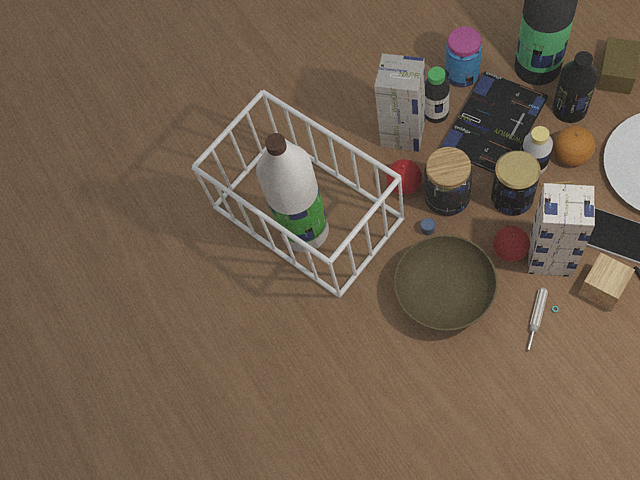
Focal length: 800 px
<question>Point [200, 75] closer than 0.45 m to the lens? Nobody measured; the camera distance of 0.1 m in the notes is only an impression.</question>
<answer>no</answer>
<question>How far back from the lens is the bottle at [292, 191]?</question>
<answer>It's 1.24 m away.</answer>
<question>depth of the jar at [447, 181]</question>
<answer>The camera is 1.34 m from the jar at [447, 181].</answer>
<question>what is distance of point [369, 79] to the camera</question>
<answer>Maybe 1.58 m.</answer>
